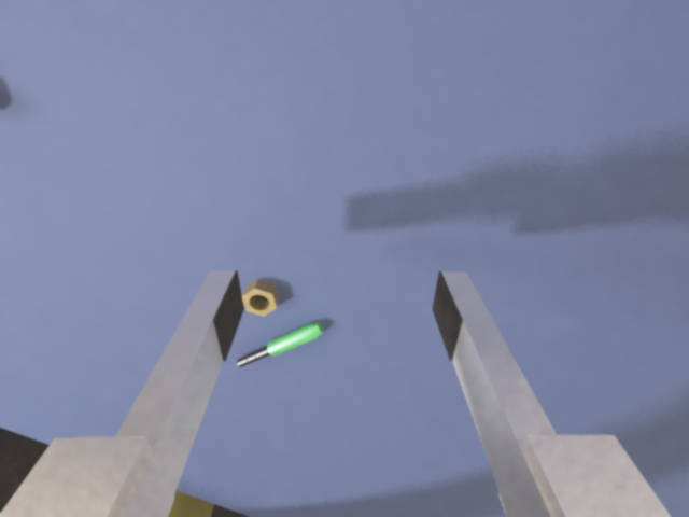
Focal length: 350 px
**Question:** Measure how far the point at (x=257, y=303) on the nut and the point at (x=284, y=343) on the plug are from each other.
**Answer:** 3.4 cm

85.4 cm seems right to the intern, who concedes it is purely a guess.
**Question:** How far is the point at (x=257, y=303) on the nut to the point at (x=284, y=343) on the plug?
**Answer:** 3.4 cm

